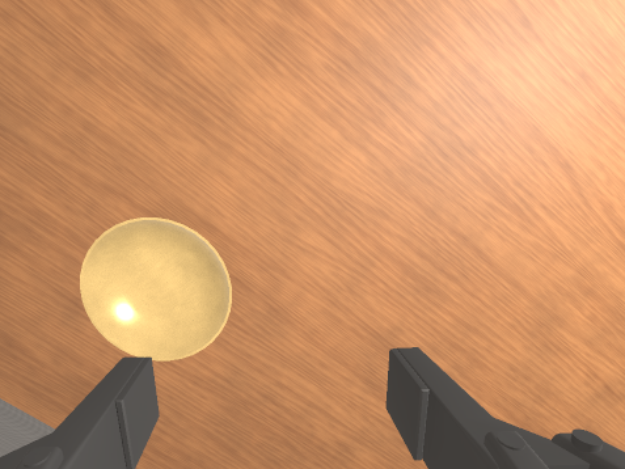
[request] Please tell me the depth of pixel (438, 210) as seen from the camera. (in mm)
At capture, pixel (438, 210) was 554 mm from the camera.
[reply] 554 mm.
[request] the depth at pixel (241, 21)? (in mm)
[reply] Roughly 476 mm.
